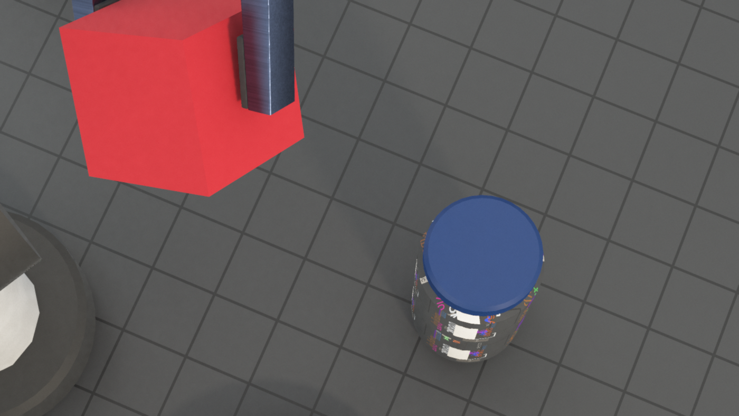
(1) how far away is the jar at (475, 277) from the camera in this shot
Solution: 708 mm.
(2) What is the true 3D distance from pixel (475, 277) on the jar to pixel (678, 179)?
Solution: 204 mm.
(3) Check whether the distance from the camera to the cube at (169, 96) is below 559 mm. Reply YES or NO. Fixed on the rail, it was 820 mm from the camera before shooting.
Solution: NO.
